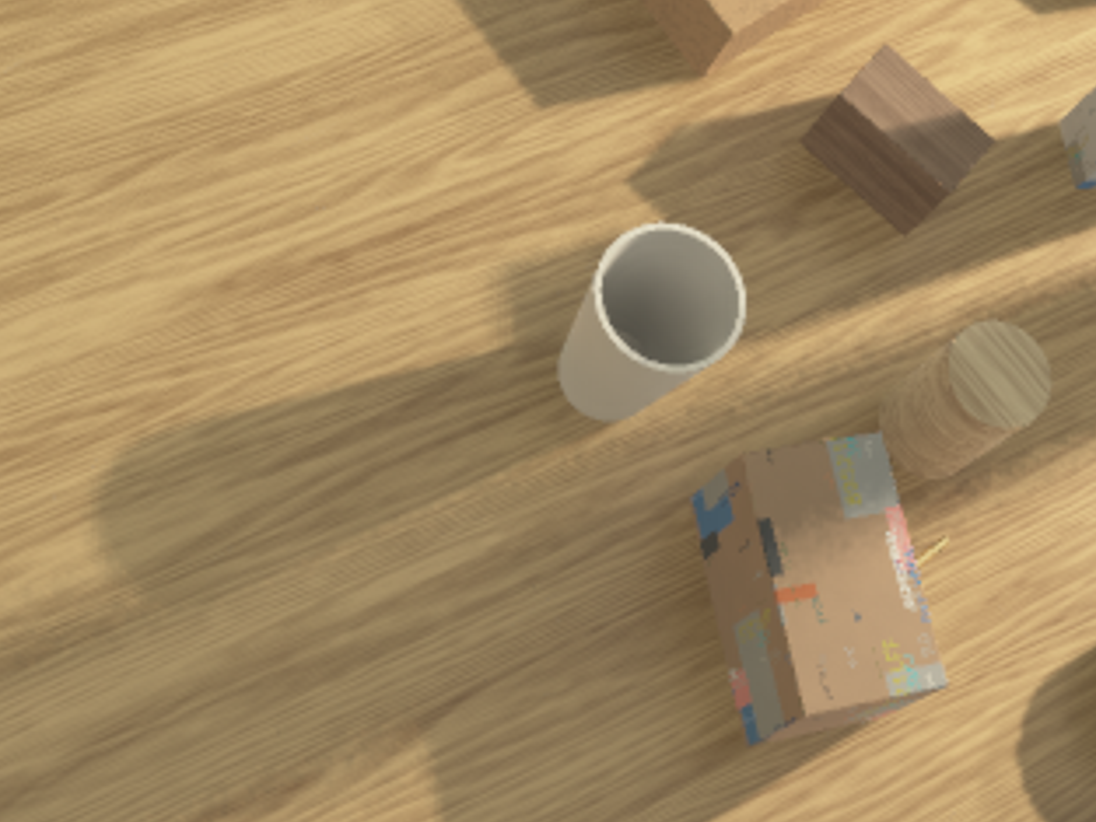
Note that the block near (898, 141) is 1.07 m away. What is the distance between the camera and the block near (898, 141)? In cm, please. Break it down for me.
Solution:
Depth ≈ 107.0 cm (from the question)
No estimate is needed, so the answer is 107.0 cm.
